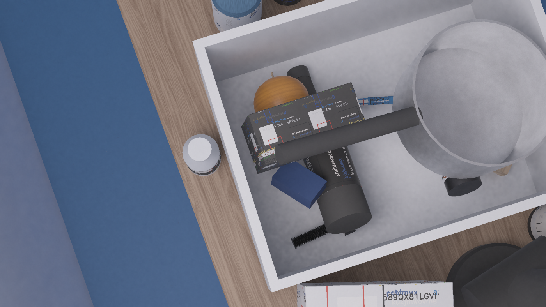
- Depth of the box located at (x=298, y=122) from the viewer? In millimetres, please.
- It's 1123 mm away.
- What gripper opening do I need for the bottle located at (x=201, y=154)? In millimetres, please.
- It's about 46 mm across.
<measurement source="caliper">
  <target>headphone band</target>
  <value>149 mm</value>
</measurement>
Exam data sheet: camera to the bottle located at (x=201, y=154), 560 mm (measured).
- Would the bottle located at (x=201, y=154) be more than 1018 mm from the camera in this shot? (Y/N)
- N
